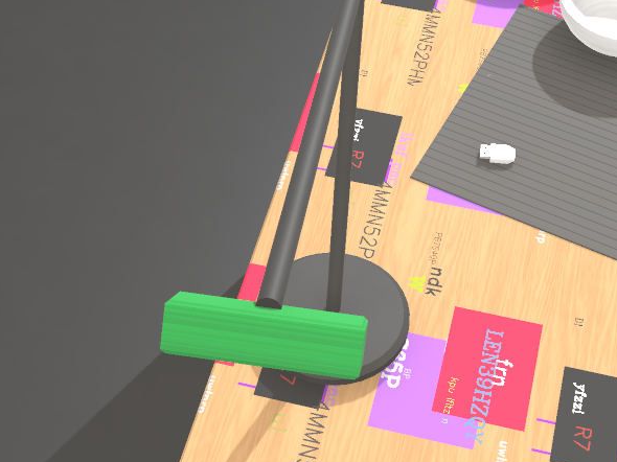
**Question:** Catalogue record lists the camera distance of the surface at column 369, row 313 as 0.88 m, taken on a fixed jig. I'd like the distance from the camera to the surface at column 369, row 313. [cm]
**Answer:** 88 cm

